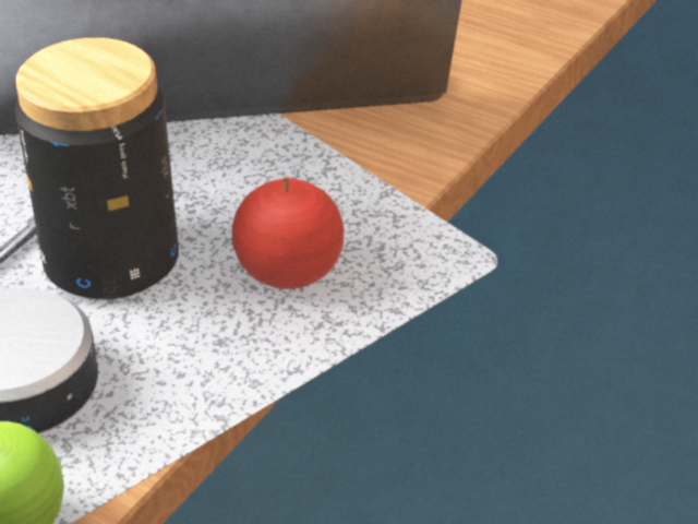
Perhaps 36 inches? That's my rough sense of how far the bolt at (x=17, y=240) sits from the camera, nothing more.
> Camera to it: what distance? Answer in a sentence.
Relative to the camera, the bolt at (x=17, y=240) sits at a depth of 32.7 inches.
